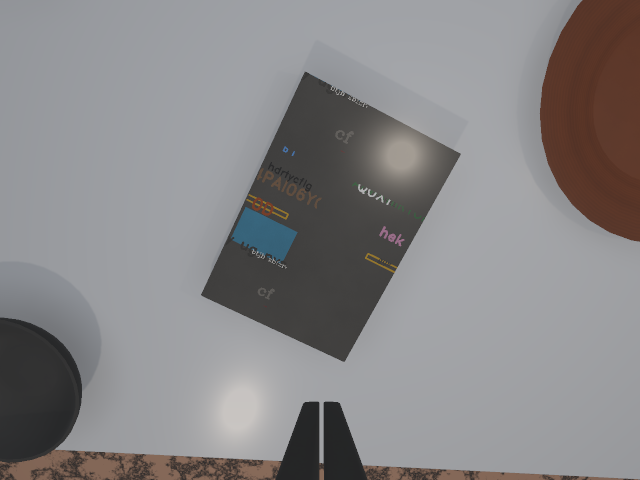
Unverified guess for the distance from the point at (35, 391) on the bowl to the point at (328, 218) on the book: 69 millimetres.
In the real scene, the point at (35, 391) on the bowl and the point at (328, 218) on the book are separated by 324 millimetres, point to point.
